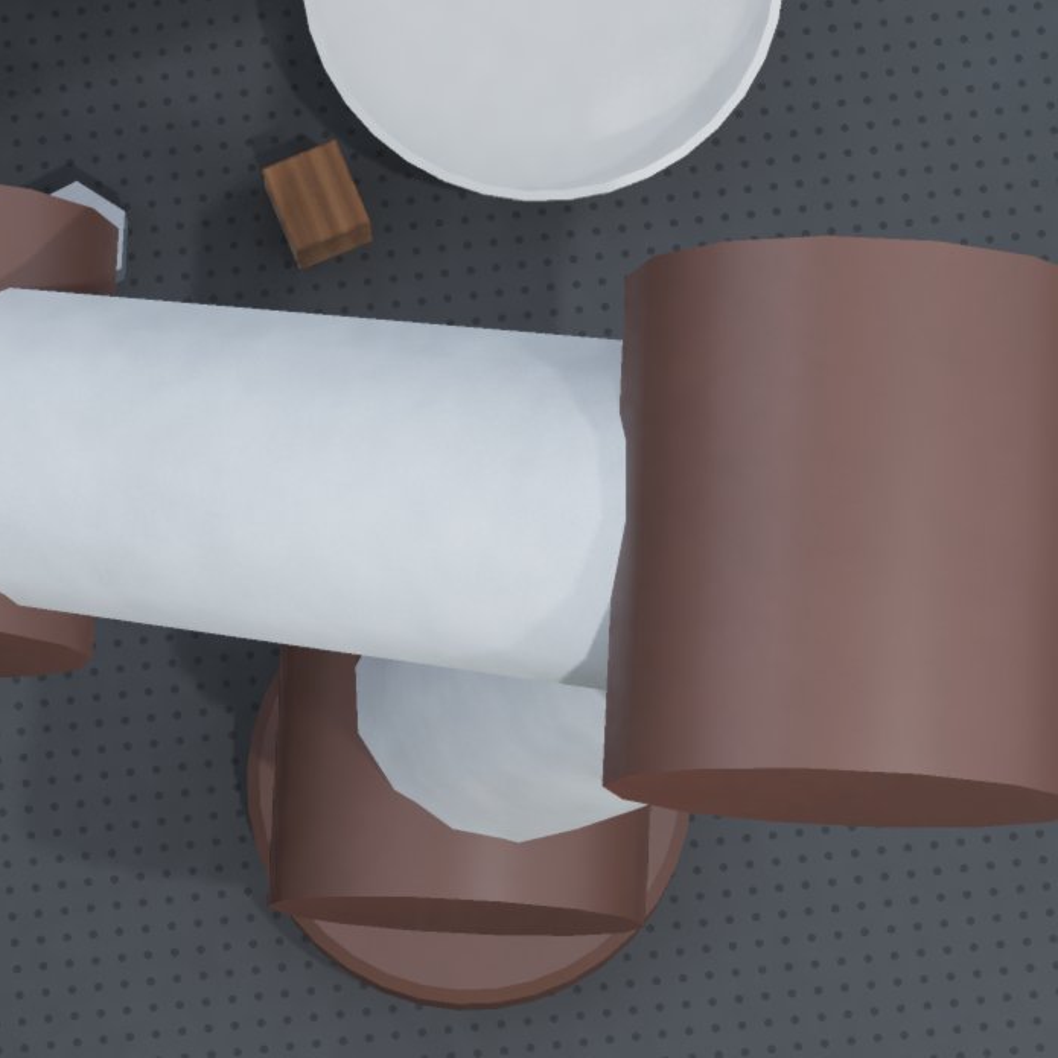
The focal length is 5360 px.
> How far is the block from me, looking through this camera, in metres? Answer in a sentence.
Relative to the camera, the block sits at a depth of 1.7 meters.
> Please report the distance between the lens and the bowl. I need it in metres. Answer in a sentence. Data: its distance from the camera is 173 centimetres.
The z-distance from the camera to the bowl is 1.73 meters.
